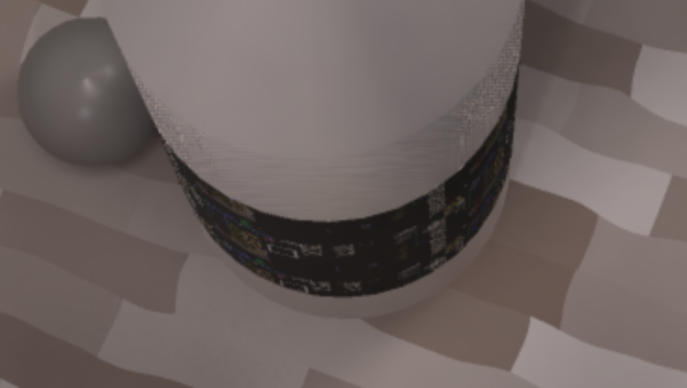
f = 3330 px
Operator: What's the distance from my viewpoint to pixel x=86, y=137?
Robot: 87.1 cm
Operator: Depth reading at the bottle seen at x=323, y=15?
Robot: 63.1 cm
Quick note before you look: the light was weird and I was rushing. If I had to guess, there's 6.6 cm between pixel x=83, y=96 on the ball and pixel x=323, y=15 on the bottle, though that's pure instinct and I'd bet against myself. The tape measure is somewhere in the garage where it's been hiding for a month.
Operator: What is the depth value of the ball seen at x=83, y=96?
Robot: 86.6 cm
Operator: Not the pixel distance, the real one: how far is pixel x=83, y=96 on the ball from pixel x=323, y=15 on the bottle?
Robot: 24.3 cm
